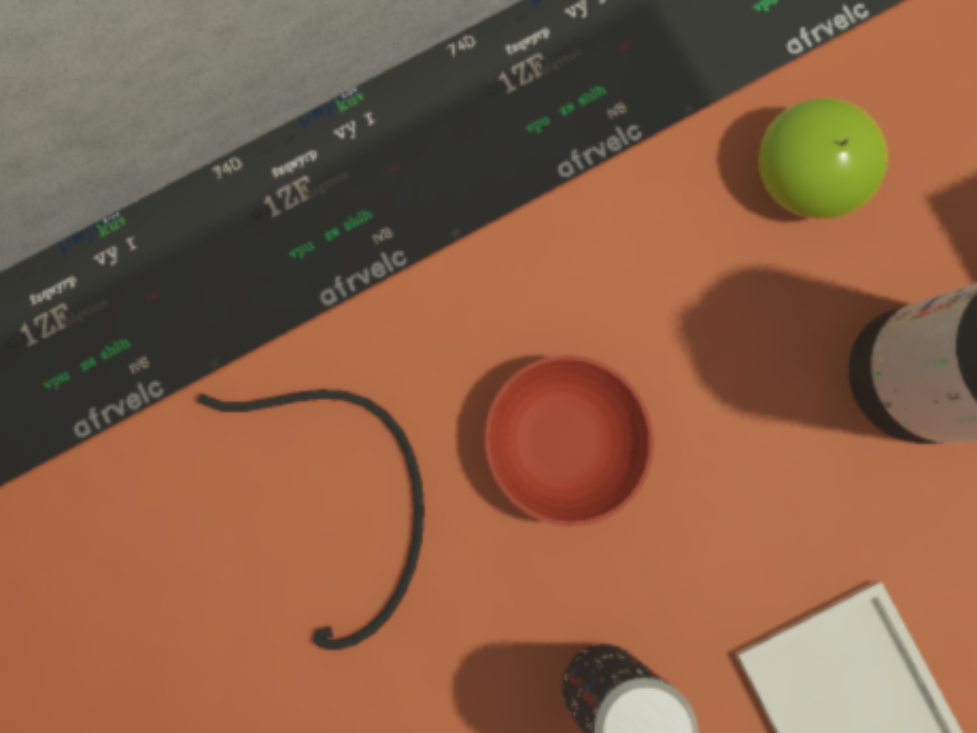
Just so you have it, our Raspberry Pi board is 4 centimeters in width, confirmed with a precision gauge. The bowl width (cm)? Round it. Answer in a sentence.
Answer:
The bowl measures 10 centimeters across.
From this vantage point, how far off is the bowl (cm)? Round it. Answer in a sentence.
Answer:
The depth of the bowl is 78 centimeters.
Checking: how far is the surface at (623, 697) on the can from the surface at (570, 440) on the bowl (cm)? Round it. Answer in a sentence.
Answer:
A straight line from the surface at (623, 697) on the can to the surface at (570, 440) on the bowl would be 19 centimeters long.
